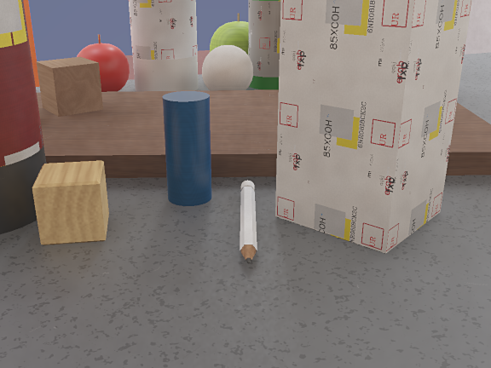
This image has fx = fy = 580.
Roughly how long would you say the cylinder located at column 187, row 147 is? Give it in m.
0.071 metres
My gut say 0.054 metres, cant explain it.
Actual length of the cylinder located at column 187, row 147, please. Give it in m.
0.071 metres
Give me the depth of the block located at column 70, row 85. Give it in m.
0.507 metres
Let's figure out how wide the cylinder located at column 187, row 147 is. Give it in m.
0.028 metres
